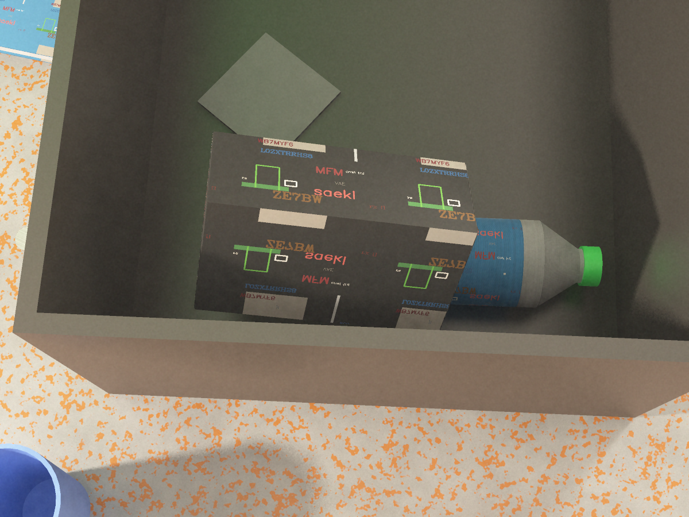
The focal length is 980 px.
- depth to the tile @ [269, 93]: 31.9in
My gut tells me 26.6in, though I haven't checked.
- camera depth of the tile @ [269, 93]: 31.9in
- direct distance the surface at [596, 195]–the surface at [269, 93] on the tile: 11in
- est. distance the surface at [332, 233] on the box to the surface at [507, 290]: 7in
